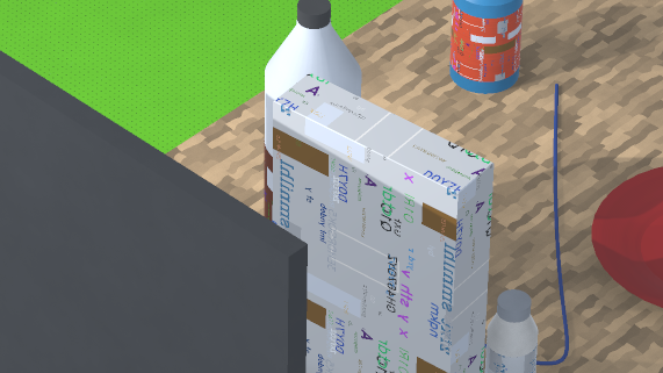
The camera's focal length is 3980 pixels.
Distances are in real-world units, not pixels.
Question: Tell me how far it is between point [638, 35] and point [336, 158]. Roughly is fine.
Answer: 0.7 metres.

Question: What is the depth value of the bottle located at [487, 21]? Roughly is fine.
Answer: 3.9 metres.

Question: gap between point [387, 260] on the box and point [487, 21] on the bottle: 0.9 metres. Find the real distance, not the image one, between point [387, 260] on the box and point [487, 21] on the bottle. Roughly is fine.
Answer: 0.9 metres.

